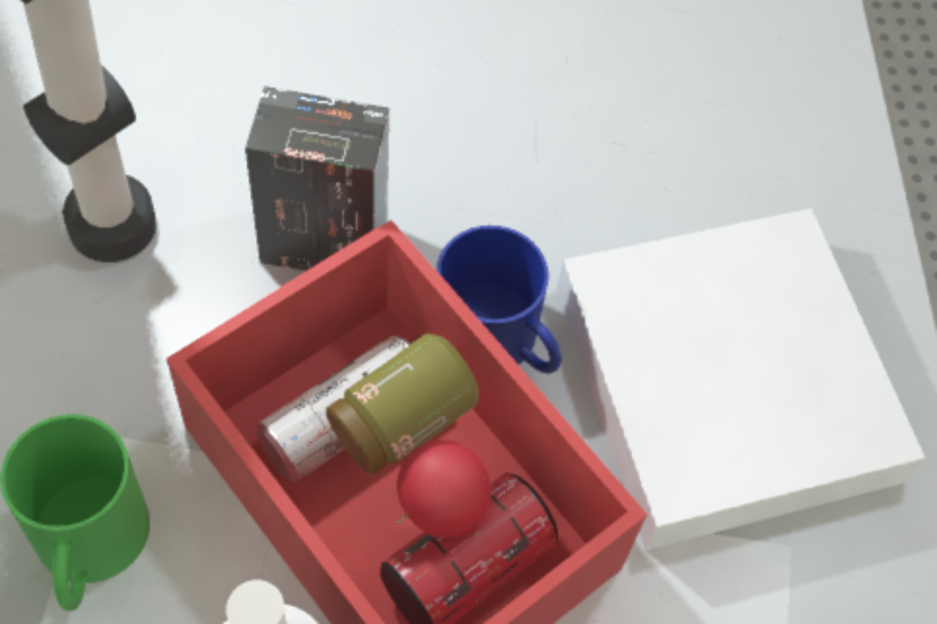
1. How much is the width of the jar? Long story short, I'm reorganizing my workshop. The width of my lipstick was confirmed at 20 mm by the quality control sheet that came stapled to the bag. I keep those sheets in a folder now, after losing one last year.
Around 60 mm
